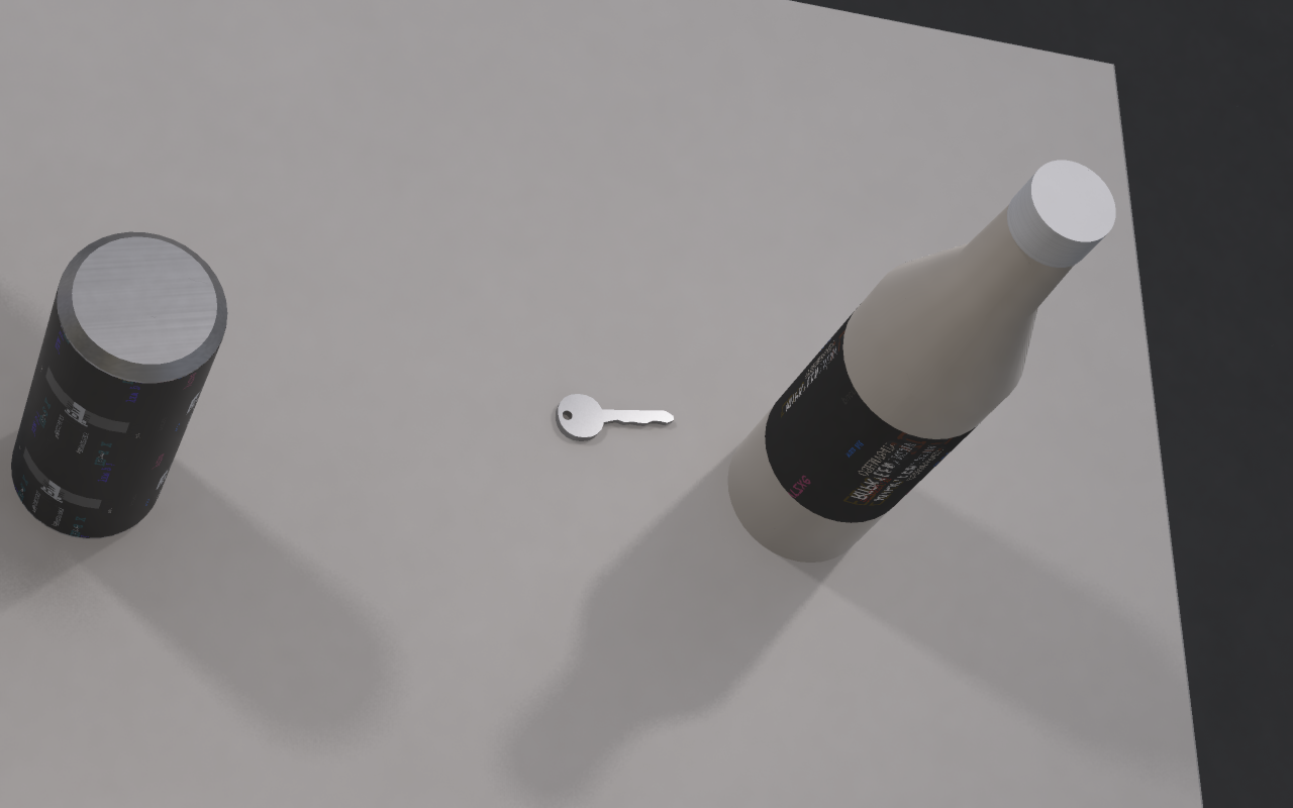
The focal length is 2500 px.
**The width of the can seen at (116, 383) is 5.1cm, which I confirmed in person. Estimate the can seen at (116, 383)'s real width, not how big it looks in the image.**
5.1cm.

